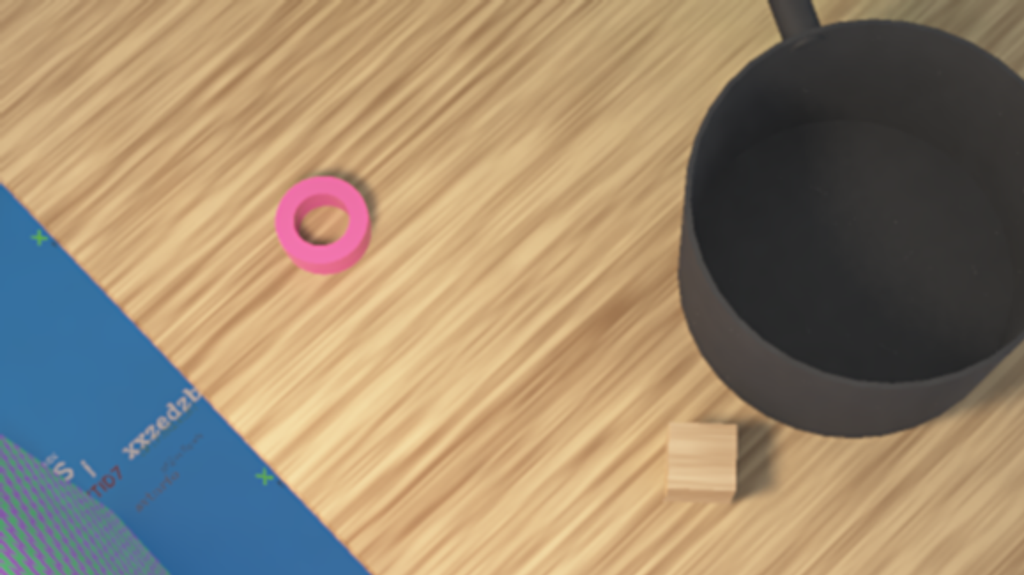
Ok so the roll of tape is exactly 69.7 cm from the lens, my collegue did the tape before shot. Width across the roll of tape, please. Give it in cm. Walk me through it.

Distance from the camera ≈ 69.7 cm (given)
Edges: (276, 225), (370, 225)
Size in the image = 370 - 276 = 94 px
Focal length ≈ 1630 px
Physical size = distance from the camera * size in the image / focal length = 69.7 * 94 / 1630 = 4.0 cm
